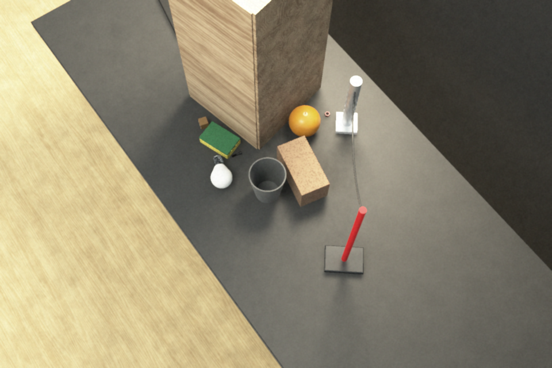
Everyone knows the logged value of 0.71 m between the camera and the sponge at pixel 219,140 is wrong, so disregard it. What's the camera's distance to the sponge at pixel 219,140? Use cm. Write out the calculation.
Physical span ≈ 6.6 cm
Edges: (213, 150), (226, 129)
Span in pixels = √((226 − 213)² + (150 − 129)²) = 25 px
Focal length ≈ 630 px
Depth = focal length × physical span ÷ span in pixels = 630 × 6.6 ÷ 25 = 166.3 cm
